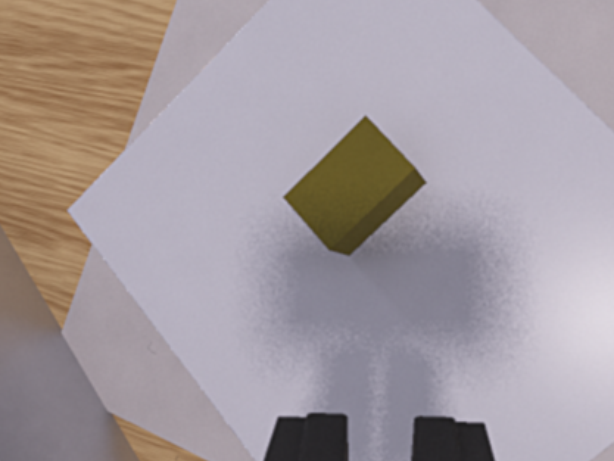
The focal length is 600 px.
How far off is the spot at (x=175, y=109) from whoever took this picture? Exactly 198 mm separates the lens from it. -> 198 mm
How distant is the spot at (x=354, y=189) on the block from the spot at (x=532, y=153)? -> Approx. 50 mm
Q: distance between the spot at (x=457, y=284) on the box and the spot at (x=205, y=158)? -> Approx. 87 mm
